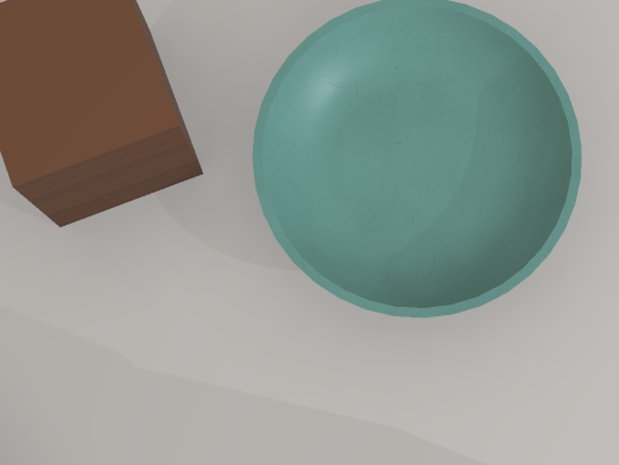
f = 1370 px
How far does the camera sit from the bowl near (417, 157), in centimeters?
43.8 cm
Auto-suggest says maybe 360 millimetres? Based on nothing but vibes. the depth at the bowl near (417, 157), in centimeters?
43.8 cm
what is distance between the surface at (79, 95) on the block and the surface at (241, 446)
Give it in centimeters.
12.1 cm
